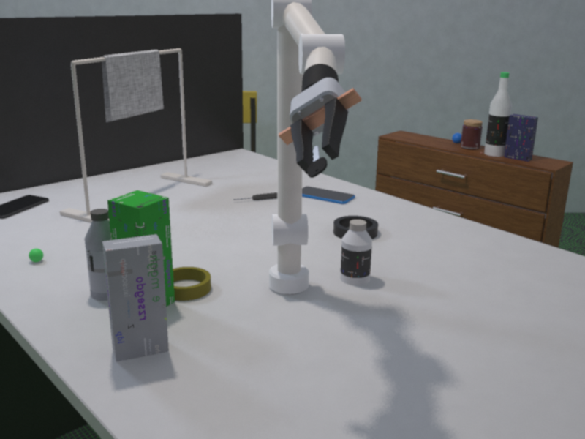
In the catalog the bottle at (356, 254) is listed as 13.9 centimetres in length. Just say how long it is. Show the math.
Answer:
Actual size = 13.9 cm (as stated)
So the length is 13.9 cm.
